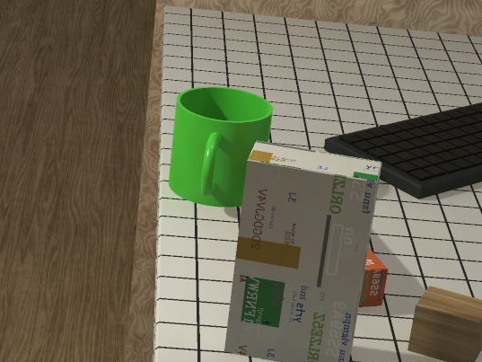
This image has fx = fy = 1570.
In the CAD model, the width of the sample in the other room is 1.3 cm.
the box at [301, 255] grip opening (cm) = 9
